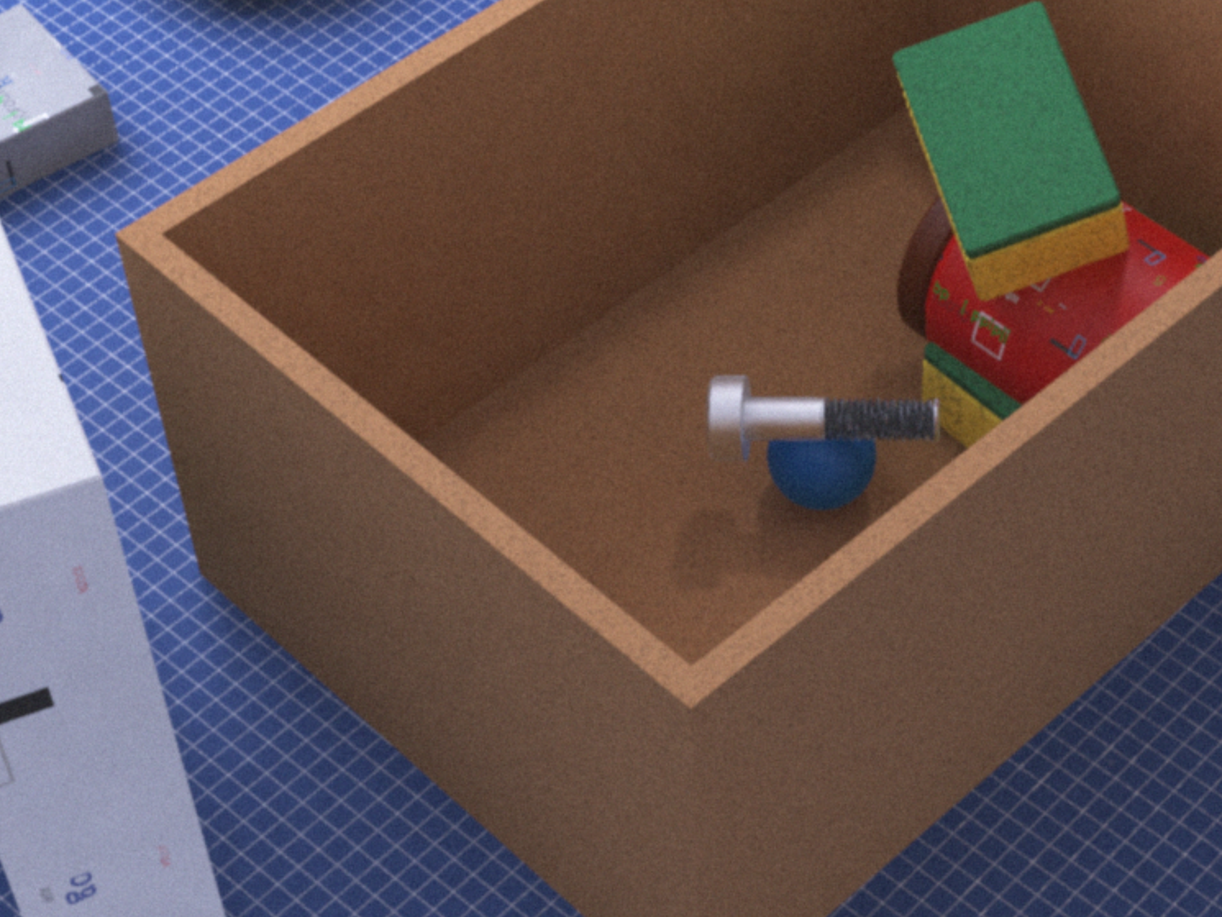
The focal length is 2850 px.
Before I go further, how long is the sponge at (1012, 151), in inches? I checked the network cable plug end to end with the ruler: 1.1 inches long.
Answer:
3.7 inches
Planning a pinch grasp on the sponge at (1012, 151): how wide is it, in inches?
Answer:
2.2 inches
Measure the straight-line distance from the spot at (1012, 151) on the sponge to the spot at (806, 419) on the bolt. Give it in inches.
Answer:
4.6 inches
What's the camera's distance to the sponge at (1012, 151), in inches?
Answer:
38.7 inches
